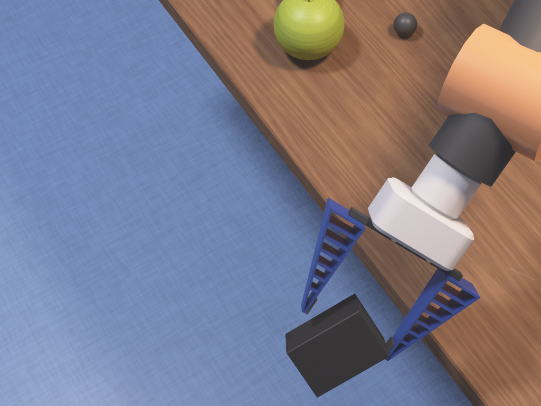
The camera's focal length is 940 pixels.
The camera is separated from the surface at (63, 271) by 66 inches.
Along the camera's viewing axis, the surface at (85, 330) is 64 inches out.
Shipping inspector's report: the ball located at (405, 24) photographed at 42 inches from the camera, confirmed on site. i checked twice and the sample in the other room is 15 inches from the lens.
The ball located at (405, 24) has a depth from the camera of 42 inches.
